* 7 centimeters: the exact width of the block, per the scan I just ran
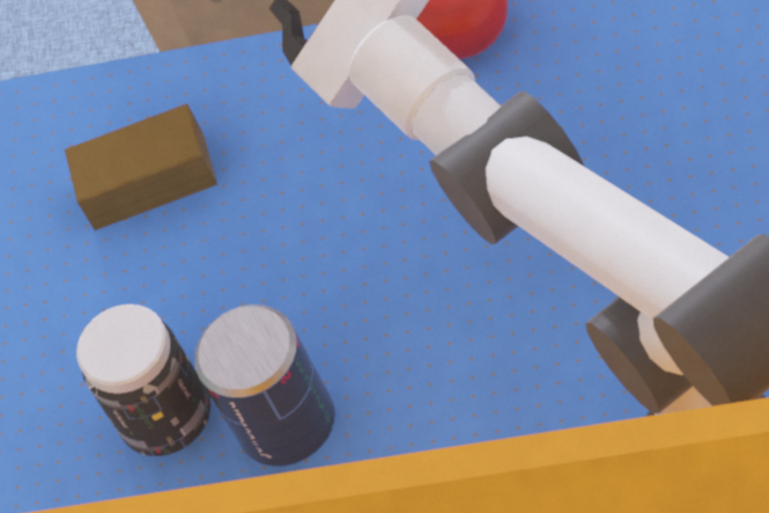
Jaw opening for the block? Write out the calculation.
Real span ~ 7.0 cm, as given
Answer: 7.0 cm
